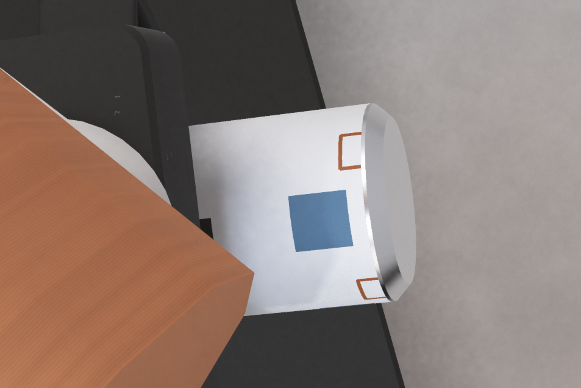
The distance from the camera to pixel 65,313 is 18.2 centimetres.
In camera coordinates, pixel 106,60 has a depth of 33.8 centimetres.
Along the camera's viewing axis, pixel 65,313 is 18.2 centimetres out.
